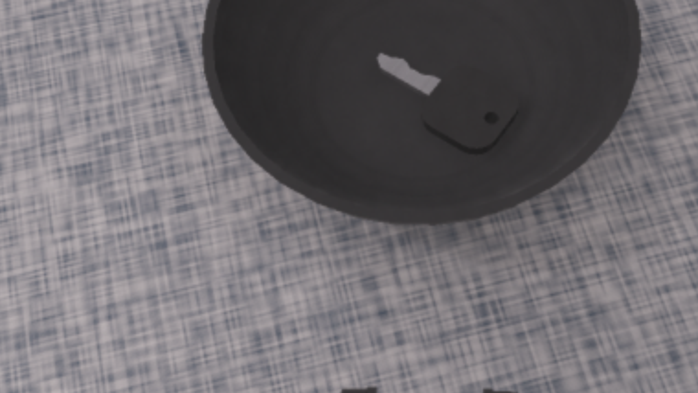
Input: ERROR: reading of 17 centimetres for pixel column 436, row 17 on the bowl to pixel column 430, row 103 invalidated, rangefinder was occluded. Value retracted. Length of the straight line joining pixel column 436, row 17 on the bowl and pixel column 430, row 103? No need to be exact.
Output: 3 centimetres.
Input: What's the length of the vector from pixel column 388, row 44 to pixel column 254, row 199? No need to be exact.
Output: 6 centimetres.
